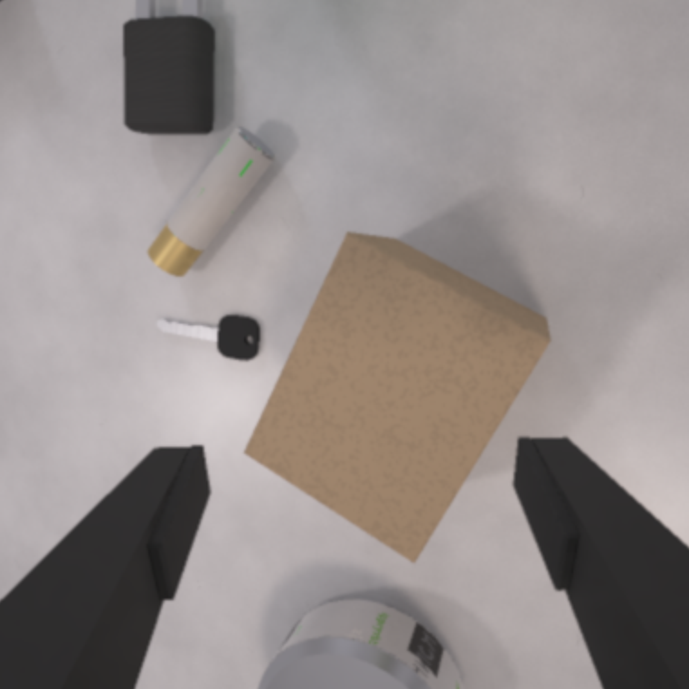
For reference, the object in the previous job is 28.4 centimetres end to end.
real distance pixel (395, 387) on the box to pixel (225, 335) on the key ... 10.7 centimetres
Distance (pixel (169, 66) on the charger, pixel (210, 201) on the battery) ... 5.5 centimetres
